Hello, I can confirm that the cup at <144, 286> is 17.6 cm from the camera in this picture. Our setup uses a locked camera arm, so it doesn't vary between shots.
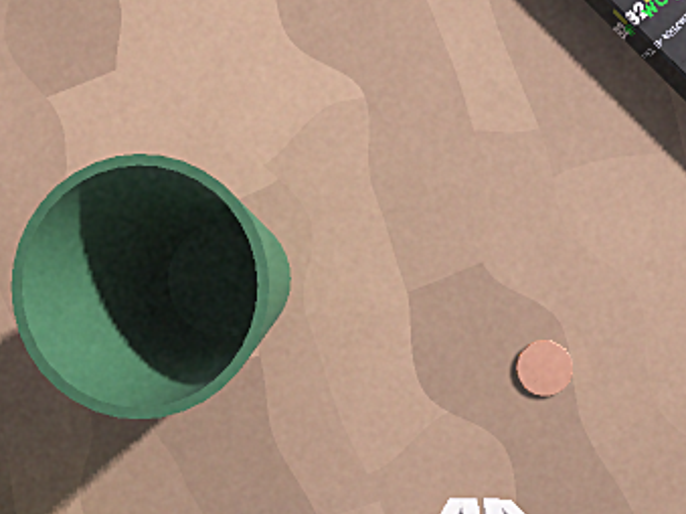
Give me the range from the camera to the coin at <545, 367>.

17.5 cm

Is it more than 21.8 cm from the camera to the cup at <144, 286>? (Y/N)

N

